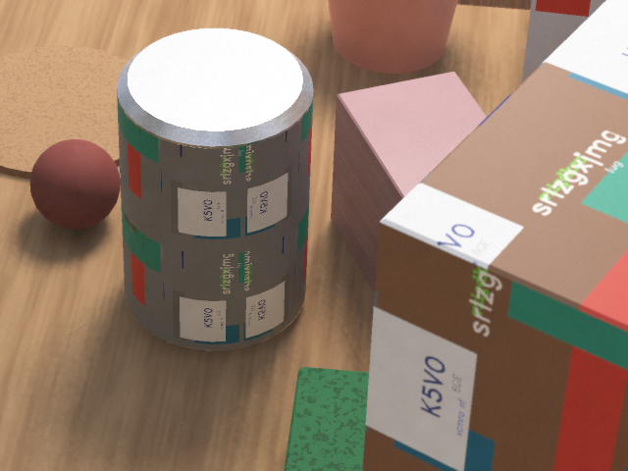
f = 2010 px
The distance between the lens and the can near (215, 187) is 74 centimeters.
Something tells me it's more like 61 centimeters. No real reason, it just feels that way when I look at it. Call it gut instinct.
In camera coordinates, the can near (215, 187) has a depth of 74 centimeters.
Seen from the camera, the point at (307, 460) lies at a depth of 72 centimeters.
